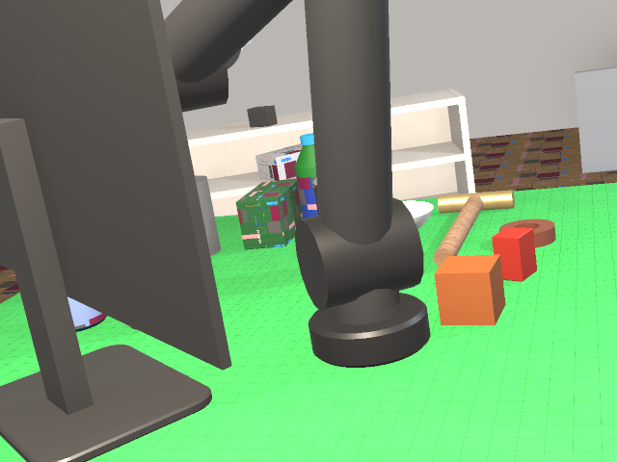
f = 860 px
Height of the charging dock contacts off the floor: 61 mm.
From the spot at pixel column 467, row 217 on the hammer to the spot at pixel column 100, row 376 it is 552 mm.
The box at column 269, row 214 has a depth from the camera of 1263 mm.
